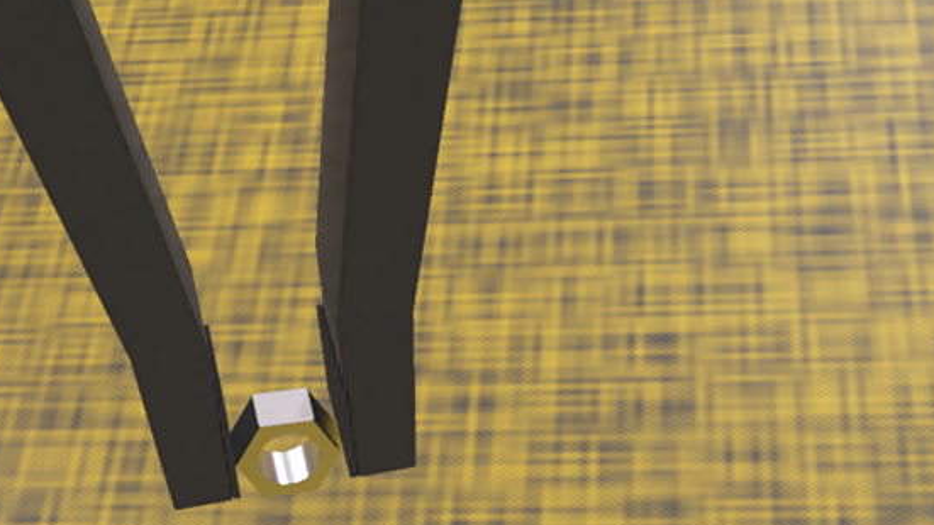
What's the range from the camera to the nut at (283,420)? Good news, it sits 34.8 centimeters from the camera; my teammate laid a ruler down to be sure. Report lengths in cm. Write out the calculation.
Distance ≈ 34.8 cm (from the question)
No estimate is needed, so the answer is 34.8 cm.
